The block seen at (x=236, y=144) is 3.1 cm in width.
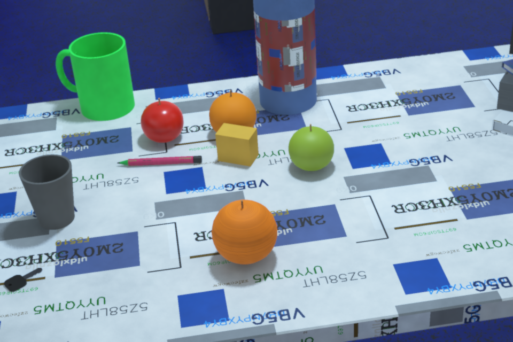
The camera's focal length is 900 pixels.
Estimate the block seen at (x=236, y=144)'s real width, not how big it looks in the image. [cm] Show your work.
True size ≈ 3.1 cm (from the question)
There's nothing to calculate: the width is 3.1 cm.
